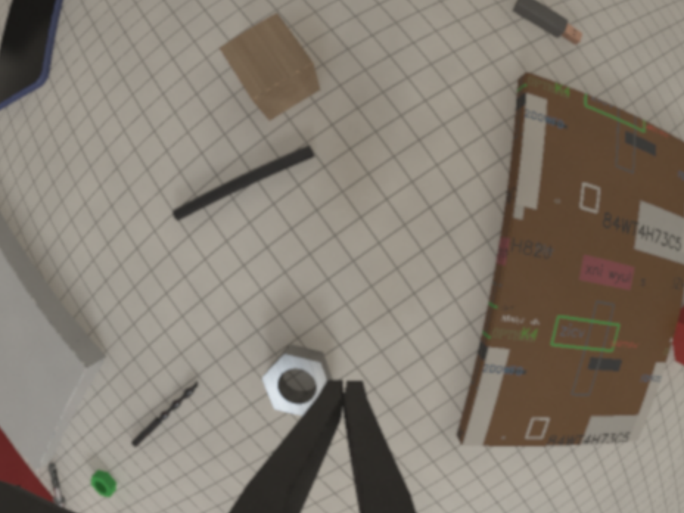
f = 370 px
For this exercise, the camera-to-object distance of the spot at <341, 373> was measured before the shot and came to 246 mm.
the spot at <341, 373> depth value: 246 mm
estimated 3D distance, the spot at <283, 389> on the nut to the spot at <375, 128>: 183 mm
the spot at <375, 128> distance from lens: 232 mm
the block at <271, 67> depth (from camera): 188 mm
